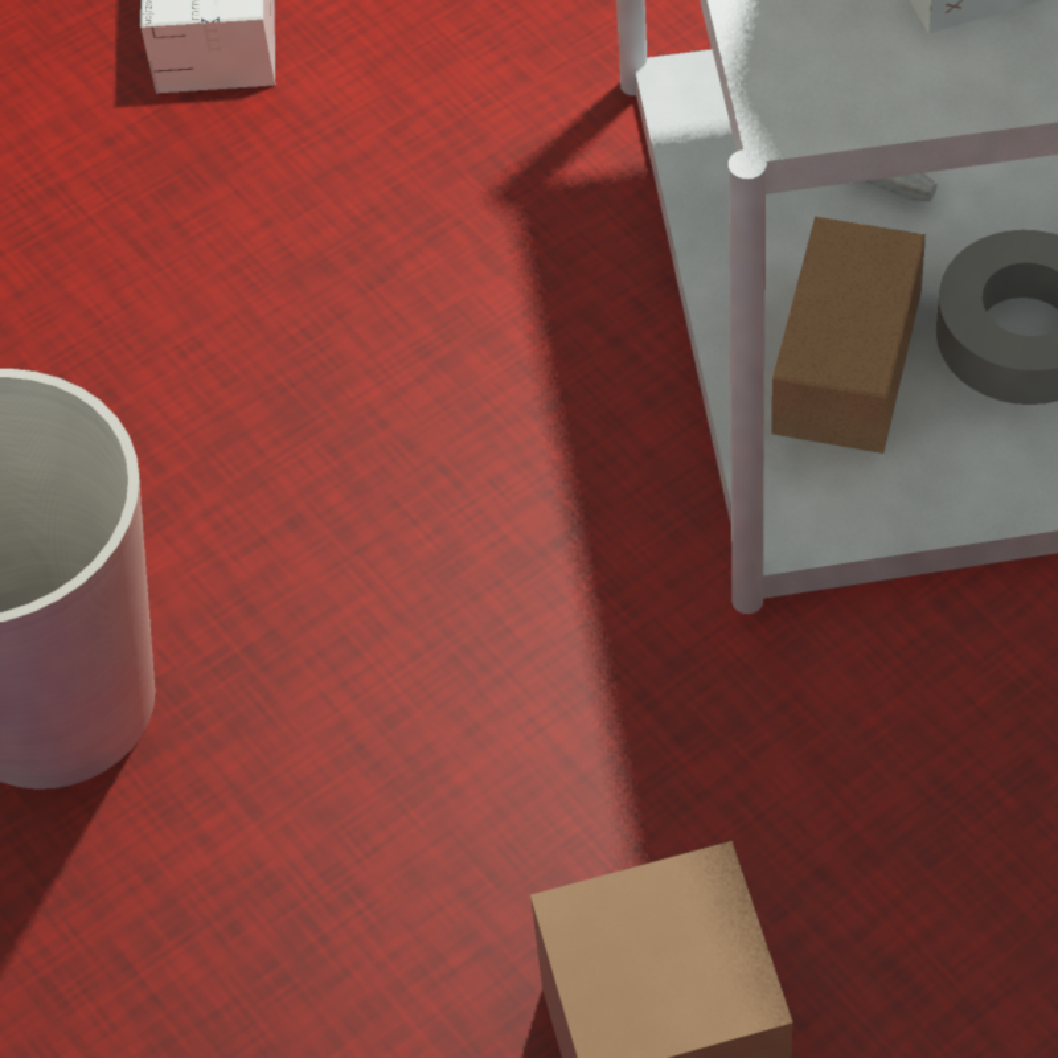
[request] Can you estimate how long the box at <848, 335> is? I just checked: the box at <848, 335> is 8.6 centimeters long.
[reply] 8.6 centimeters
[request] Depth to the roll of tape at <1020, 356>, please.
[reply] about 113.3 centimeters
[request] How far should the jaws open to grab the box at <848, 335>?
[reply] about 4.6 centimeters
